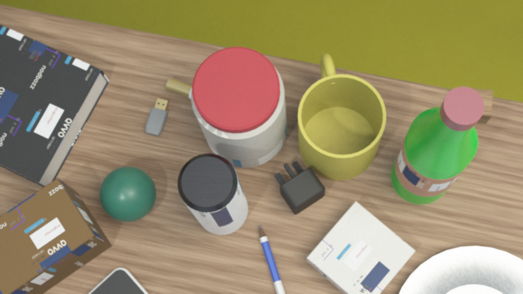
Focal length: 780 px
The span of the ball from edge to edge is 5.5 cm.
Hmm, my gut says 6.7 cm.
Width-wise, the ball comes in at 5.5 cm.
